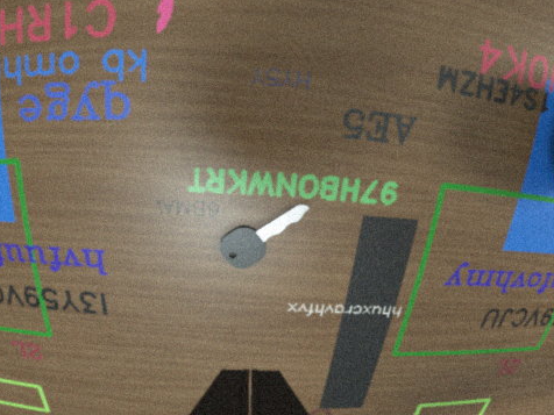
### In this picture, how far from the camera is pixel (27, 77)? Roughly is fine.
19 centimetres

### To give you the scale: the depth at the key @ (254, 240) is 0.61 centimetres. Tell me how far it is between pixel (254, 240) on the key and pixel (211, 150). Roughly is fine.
5 centimetres

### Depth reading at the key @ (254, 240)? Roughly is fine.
Roughly 23 centimetres. The 0.61 centimetres figure must have the wrong number or unit.

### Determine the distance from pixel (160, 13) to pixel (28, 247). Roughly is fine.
15 centimetres

